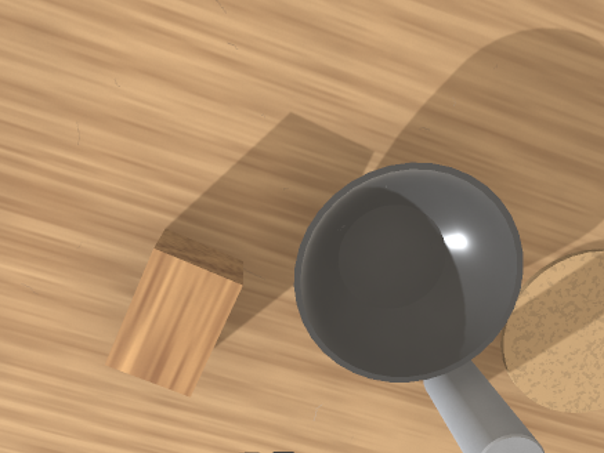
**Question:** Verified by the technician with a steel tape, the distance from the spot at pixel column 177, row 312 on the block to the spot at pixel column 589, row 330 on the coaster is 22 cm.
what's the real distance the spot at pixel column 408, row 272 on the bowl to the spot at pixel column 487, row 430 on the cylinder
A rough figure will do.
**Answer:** 8 cm.

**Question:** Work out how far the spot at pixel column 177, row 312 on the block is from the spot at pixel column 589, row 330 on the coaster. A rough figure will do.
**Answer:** 22 cm.

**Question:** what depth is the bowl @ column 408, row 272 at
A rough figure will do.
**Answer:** 30 cm.

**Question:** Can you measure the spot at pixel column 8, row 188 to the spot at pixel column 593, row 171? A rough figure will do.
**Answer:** 29 cm.

